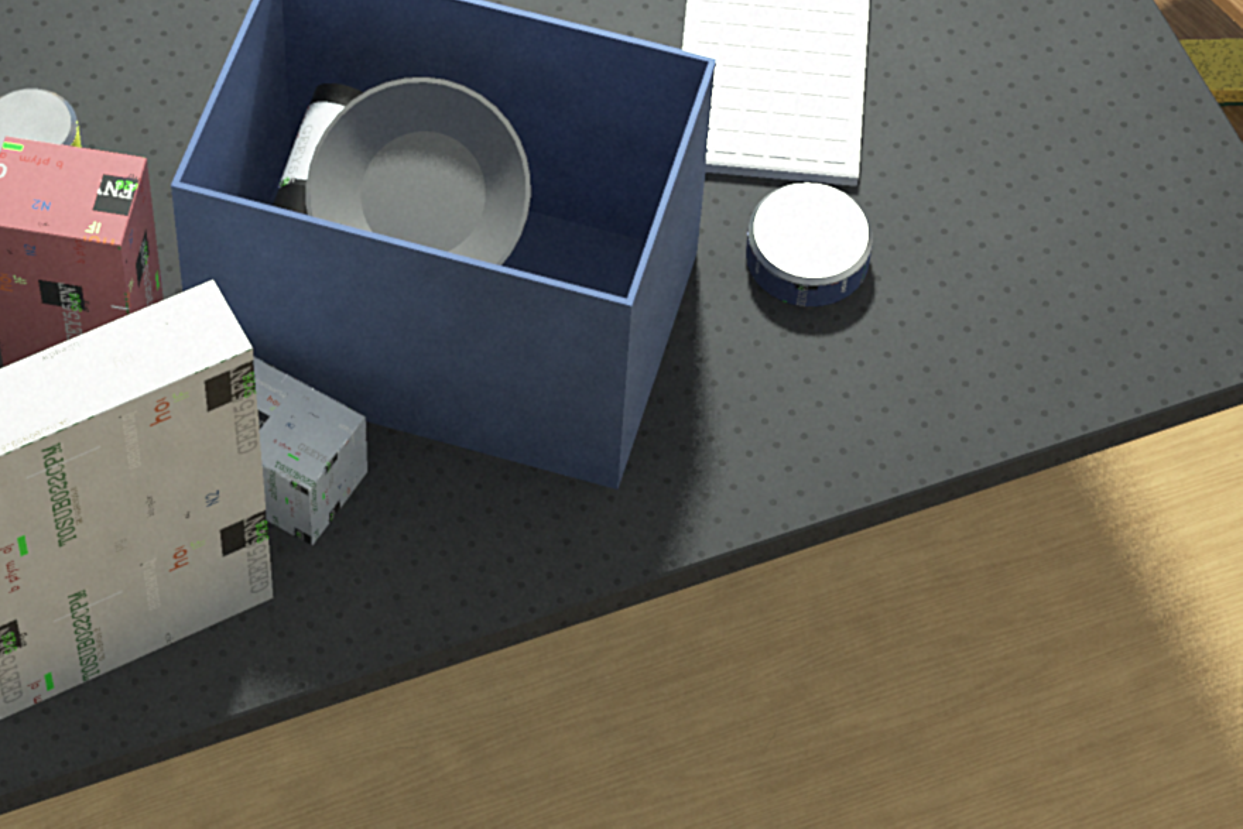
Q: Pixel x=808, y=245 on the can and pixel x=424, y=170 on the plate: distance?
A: About 0.9 ft
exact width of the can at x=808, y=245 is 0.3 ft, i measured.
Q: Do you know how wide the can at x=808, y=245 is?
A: 0.3 ft
